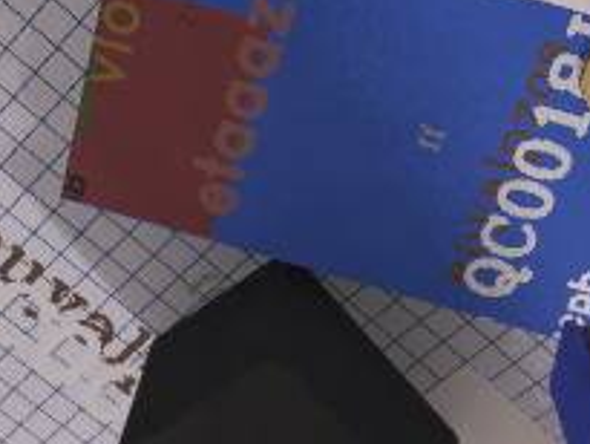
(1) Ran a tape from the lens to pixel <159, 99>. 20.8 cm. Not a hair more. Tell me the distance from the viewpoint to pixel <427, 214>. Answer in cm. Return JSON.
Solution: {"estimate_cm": 21.8}
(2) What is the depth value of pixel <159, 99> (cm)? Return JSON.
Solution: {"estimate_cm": 20.8}
